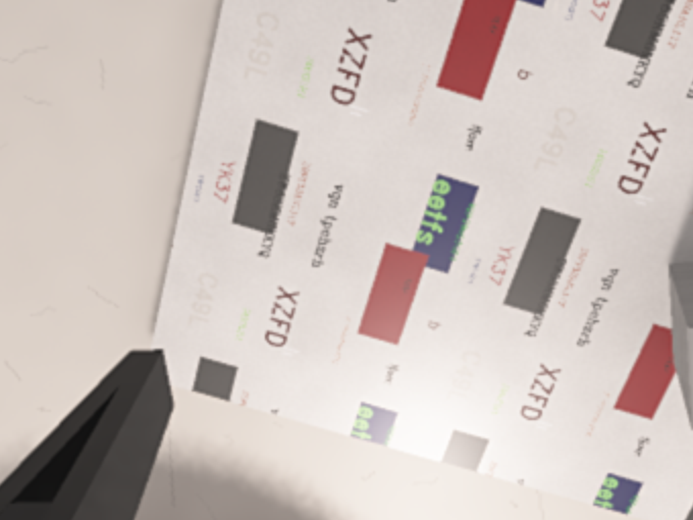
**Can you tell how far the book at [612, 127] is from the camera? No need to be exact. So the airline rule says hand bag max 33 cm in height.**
Around 21 cm

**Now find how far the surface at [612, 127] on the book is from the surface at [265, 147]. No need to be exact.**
Around 8 cm

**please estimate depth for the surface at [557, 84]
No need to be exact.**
Around 21 cm

